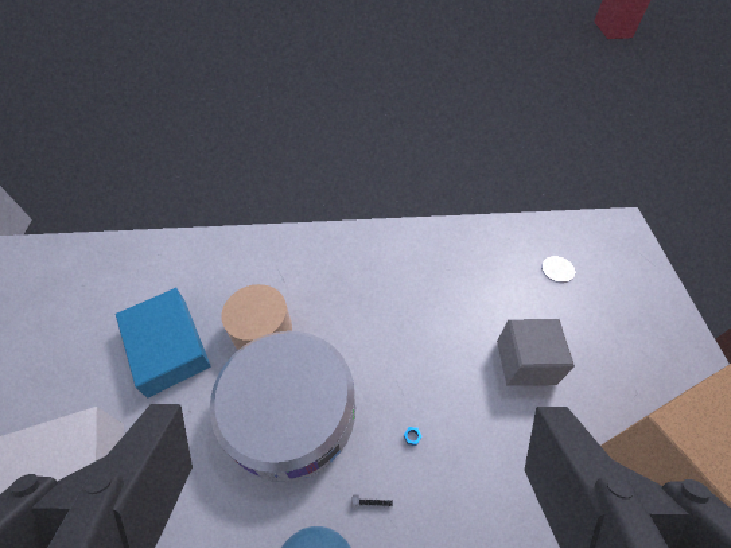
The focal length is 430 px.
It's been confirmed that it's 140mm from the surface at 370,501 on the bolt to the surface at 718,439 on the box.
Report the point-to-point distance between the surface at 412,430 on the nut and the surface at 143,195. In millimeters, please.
1410mm
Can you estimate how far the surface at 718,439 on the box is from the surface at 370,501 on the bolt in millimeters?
140mm
